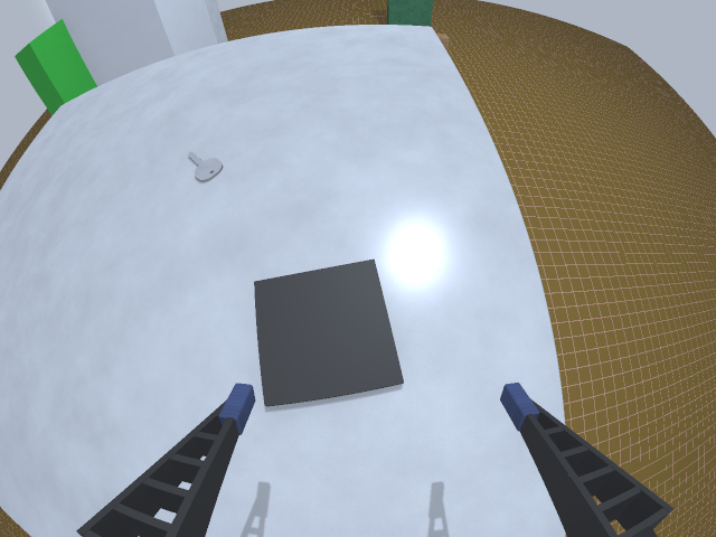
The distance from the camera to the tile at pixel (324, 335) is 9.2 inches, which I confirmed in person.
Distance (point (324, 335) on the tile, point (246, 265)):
4 inches
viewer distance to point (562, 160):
66.1 inches
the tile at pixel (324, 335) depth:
9.2 inches
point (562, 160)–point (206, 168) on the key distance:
83.9 inches
